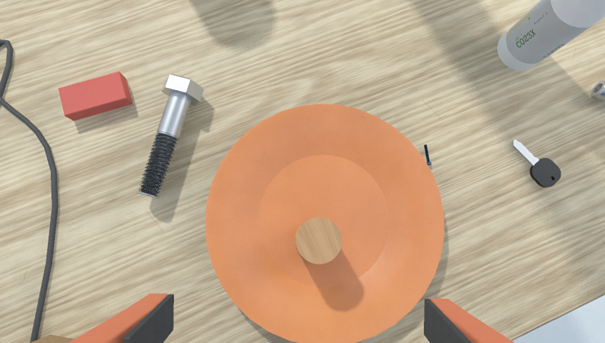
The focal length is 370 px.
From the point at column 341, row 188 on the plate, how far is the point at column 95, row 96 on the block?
Around 234 millimeters.
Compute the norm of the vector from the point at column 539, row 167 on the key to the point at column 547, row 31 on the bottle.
approx 121 millimeters
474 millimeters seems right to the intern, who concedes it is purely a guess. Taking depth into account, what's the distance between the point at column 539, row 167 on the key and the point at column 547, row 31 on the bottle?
They're about 121 millimeters apart.
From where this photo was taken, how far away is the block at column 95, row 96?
Estimated at 328 millimeters.
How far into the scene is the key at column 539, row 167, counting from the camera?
It's roughly 346 millimeters from the lens.
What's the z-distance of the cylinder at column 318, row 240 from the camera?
It's roughly 274 millimeters from the lens.
